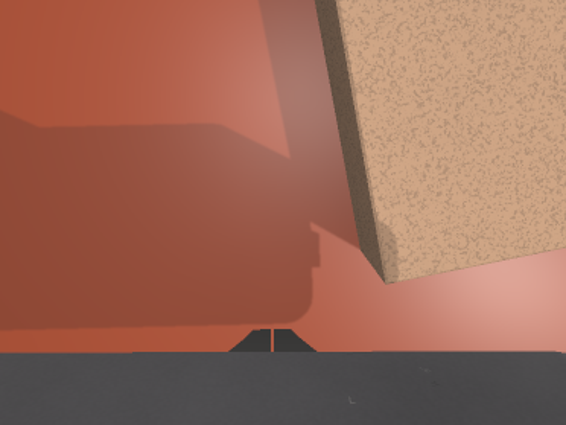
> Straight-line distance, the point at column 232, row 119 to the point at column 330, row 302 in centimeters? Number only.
7.9
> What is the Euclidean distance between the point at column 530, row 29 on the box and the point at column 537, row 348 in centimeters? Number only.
12.5
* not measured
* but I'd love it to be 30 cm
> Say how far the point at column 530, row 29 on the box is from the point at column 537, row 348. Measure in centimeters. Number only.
12.5
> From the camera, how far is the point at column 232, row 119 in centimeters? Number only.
16.3
